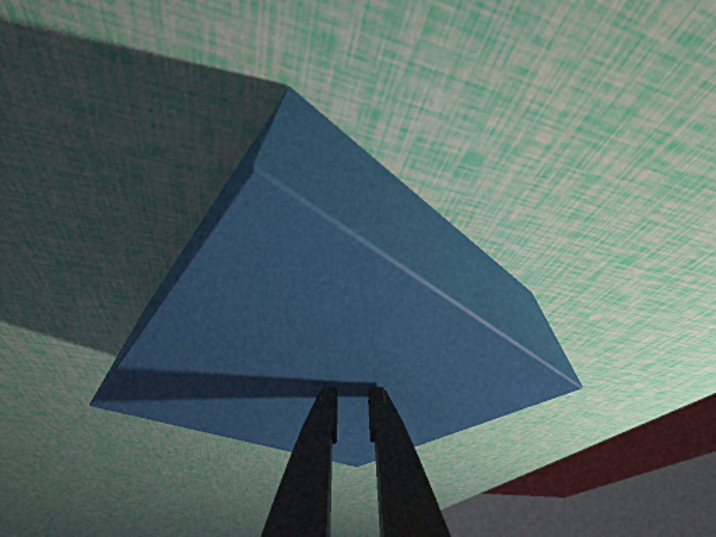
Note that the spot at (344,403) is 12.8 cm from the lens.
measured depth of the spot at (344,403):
12.8 cm
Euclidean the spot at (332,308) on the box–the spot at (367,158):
5 cm
